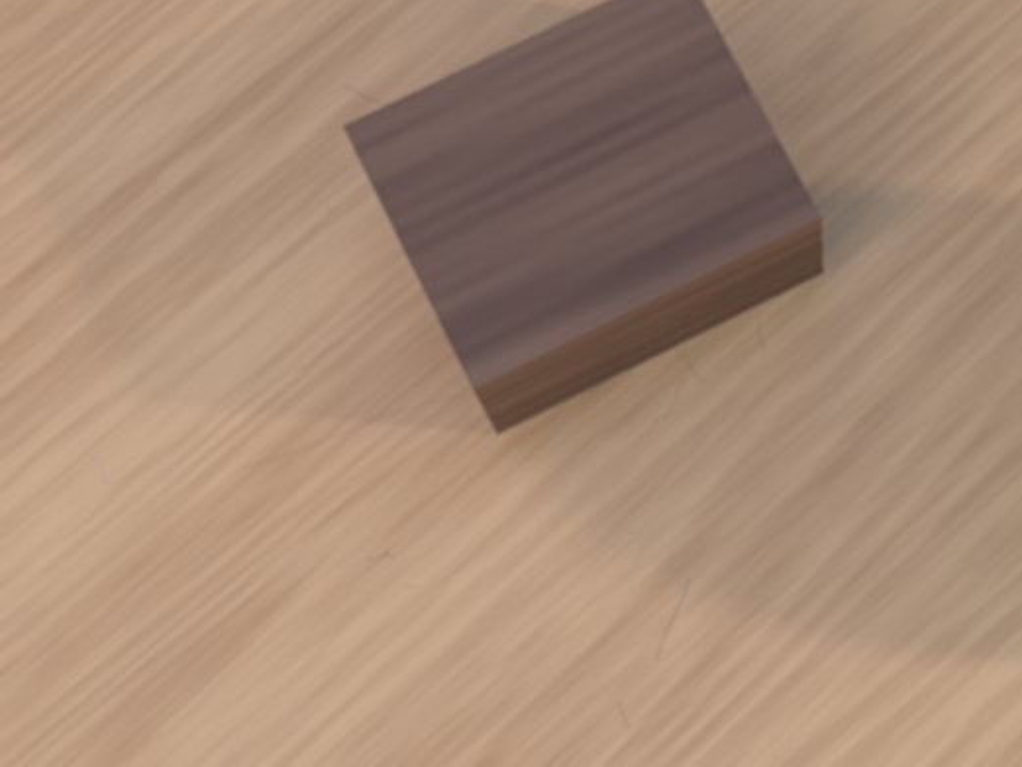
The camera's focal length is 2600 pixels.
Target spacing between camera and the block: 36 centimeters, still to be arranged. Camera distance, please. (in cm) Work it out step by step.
True size ≈ 5.8 cm
Edge pixels: (420, 280), (762, 111)
Size in pixels = √((762 − 420)² + (280 − 111)²) = 381 px
Distance = focal length × true size / size in pixels = 2600 × 5.8 / 381 = 39.6 cm
